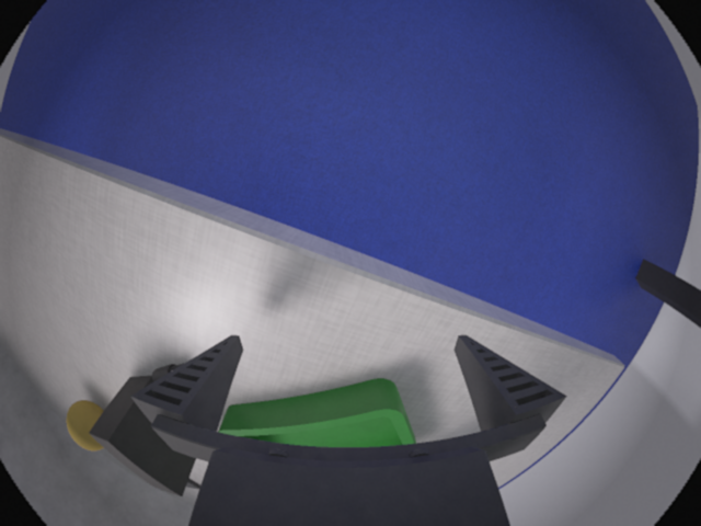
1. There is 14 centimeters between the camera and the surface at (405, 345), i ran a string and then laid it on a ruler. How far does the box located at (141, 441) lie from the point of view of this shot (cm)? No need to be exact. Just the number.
11
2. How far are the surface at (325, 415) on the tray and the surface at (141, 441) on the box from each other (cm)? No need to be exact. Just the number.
15
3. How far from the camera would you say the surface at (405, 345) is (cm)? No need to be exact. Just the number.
14
